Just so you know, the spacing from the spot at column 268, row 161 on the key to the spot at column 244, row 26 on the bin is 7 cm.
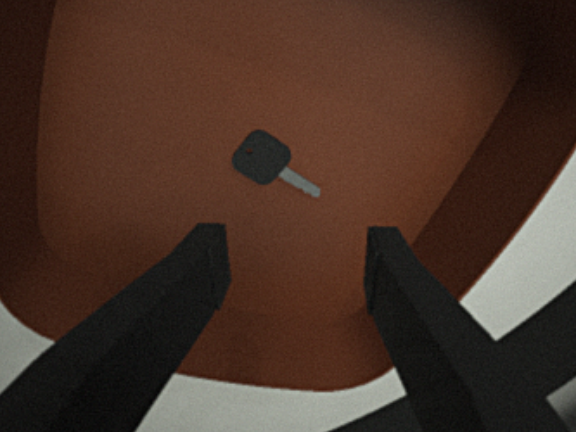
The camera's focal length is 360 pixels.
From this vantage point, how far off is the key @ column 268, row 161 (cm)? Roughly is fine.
About 19 cm.
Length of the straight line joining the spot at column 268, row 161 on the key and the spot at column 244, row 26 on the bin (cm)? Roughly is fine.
7 cm.
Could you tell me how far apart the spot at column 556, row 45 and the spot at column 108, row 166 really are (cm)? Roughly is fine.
About 25 cm.
